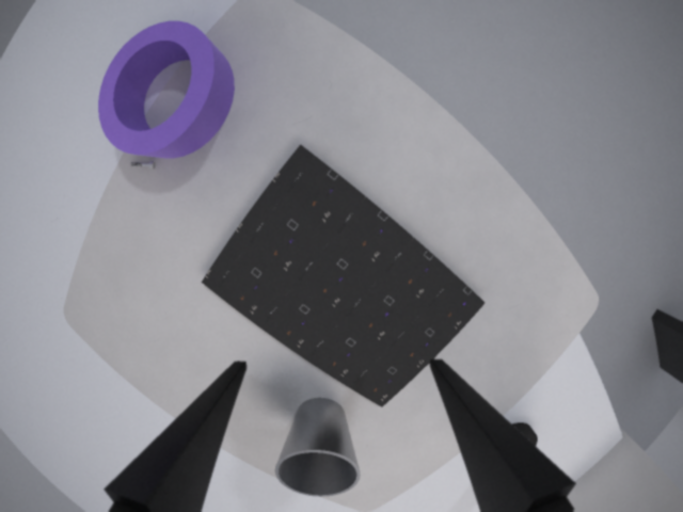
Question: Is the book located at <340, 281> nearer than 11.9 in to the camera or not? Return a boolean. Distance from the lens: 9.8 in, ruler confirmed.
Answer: True

